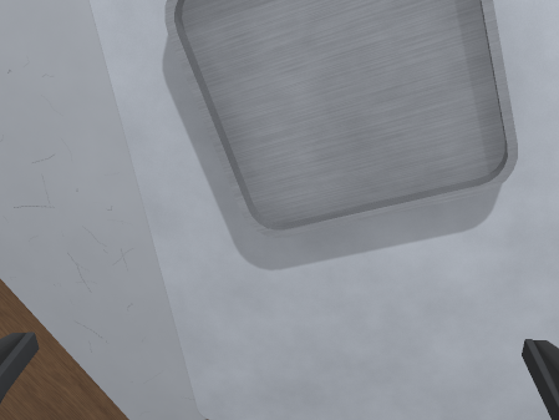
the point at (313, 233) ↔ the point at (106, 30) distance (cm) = 20.1
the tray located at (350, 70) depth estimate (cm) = 36.9
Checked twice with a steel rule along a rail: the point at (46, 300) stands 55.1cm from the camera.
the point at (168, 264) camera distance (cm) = 50.1
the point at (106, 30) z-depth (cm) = 42.7
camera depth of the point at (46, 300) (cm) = 55.1
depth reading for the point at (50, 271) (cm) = 53.4
